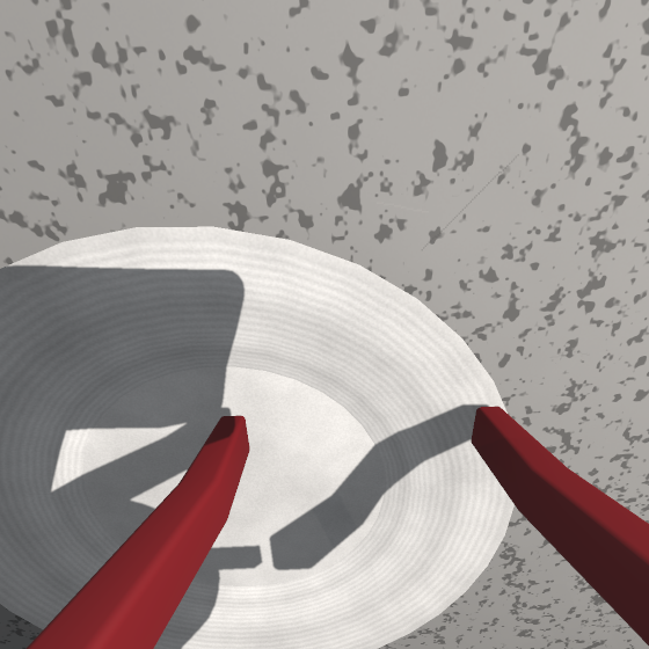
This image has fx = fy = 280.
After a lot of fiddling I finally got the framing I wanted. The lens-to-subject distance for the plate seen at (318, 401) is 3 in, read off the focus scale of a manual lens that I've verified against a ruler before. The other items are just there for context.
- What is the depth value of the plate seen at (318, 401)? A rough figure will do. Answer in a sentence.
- The depth is 3 in.
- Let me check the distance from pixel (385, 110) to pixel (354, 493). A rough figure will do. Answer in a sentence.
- I get 4 in.
